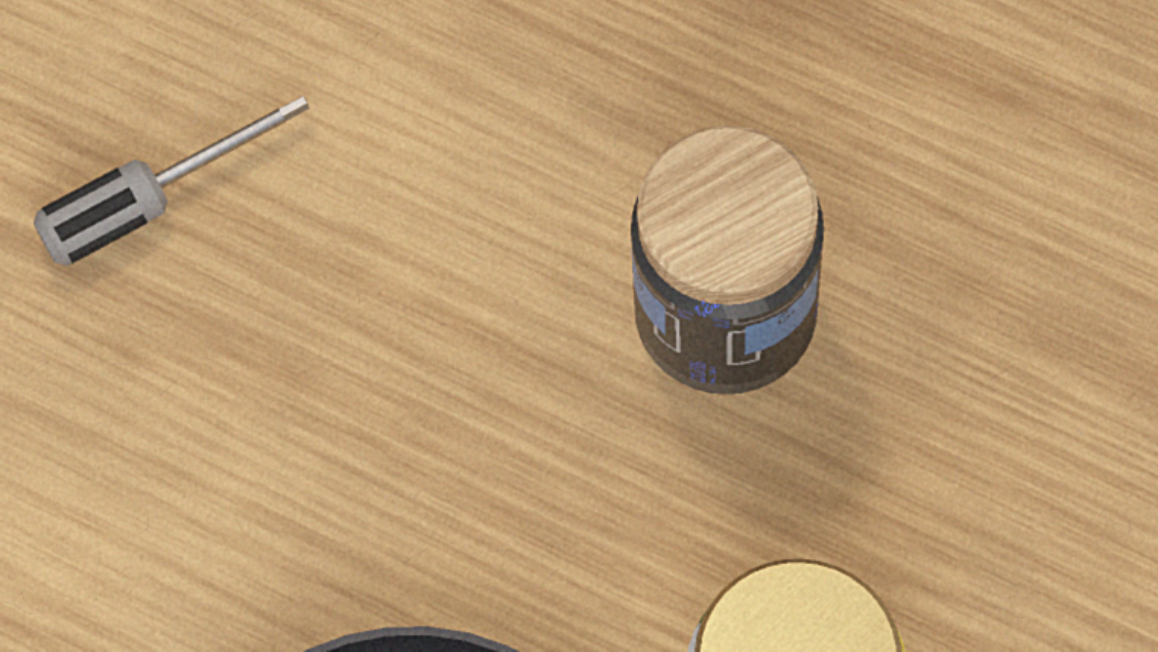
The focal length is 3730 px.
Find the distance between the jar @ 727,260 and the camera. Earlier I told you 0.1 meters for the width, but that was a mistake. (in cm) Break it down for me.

True size ≈ 6.2 cm
Endpoints: (632, 259), (821, 259)
Size in the image = 821 − 632 = 189 px
Depth = focal length × true size / size in the image = 3730 × 6.2 / 189 = 122.4 cm
